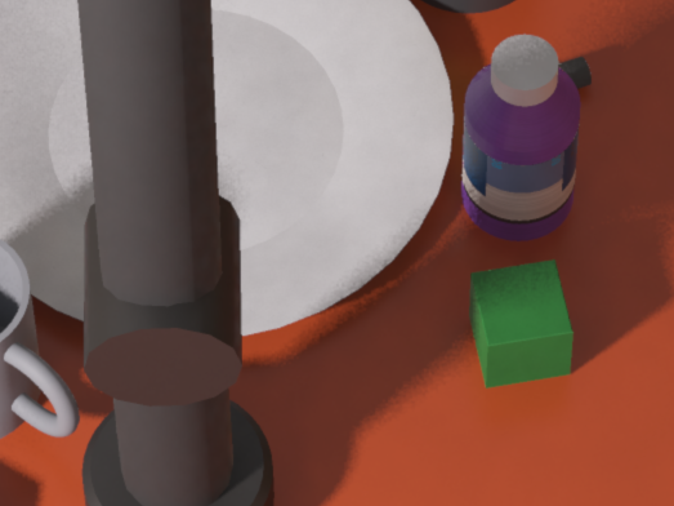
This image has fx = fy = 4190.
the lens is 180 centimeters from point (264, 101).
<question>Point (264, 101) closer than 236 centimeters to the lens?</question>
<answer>Yes.</answer>
